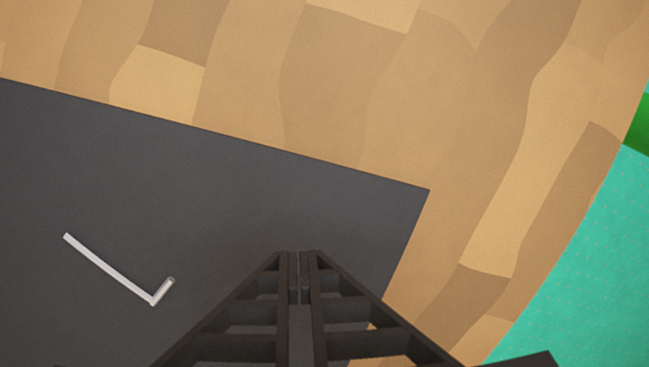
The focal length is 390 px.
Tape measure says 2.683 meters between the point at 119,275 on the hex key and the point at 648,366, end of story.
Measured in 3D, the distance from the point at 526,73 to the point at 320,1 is 0.107 meters.
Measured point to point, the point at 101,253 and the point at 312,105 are 0.15 meters apart.
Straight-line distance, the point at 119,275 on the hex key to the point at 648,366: 2.683 meters.
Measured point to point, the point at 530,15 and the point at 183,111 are 0.176 meters apart.
